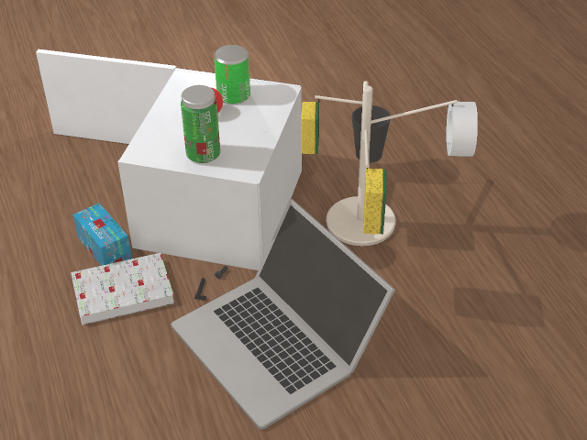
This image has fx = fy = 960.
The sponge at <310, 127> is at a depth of 192 centimeters.
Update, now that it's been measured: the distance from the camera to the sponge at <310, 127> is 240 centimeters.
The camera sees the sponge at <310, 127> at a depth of 240 centimeters.
